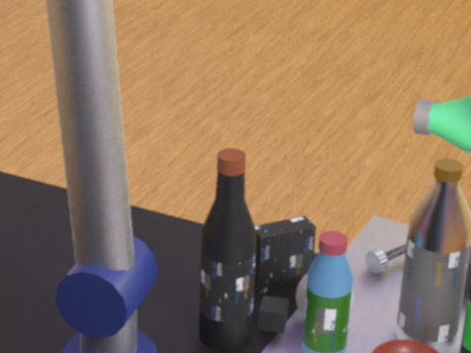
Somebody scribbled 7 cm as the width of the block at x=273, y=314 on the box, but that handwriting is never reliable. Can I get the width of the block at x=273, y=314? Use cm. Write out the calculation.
Distance from the camera ≈ 134.0 cm
Endpoints: (258, 312), (287, 316)
Size in the image = √((287 − 258)² + (316 − 312)²) = 29 px
Focal length ≈ 1180 px
Real size = distance from the camera × size in the image / focal length = 134.0 × 29 / 1180 = 3.3 cm
